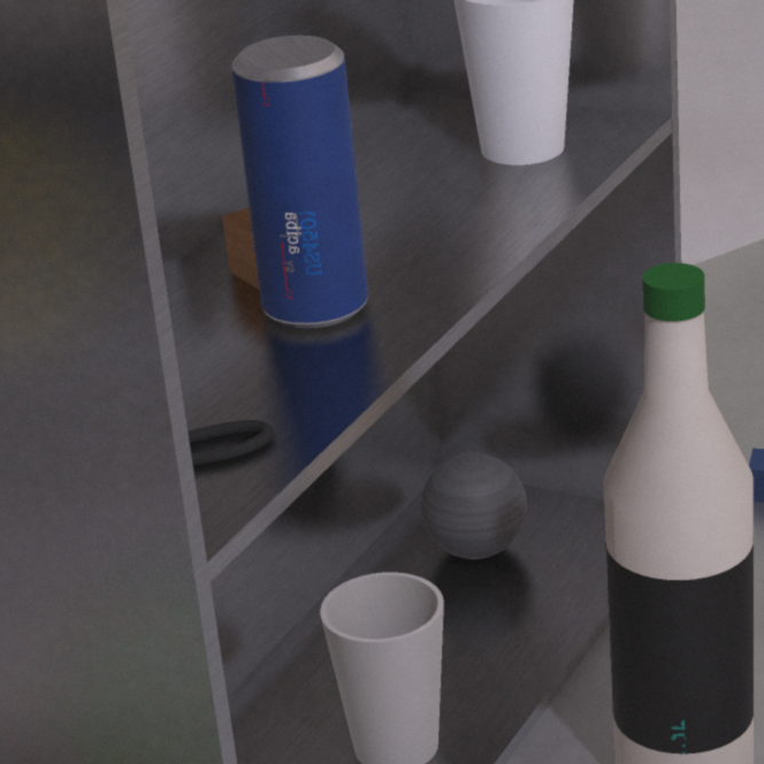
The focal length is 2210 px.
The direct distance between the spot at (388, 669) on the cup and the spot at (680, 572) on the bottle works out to 17.1 centimeters.
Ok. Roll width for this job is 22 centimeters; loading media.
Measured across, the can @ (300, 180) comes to 5.2 centimeters.
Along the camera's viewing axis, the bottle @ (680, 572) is 110.9 centimeters out.
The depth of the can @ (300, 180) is 104 centimeters.
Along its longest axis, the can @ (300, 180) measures 14 centimeters.
